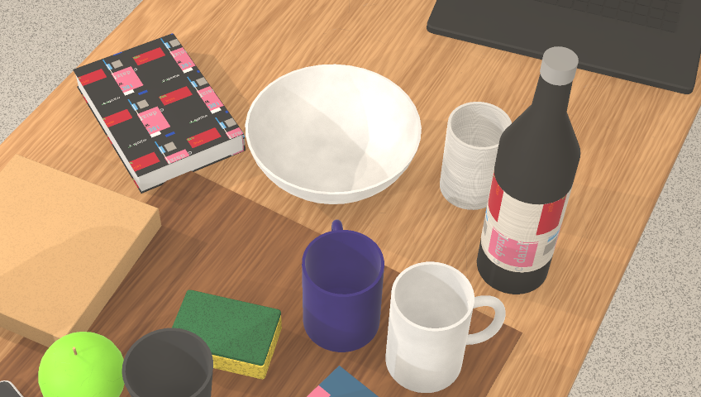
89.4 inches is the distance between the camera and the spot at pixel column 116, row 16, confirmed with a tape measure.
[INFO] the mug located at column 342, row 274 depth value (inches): 38.1
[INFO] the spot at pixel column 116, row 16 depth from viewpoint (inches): 89.4
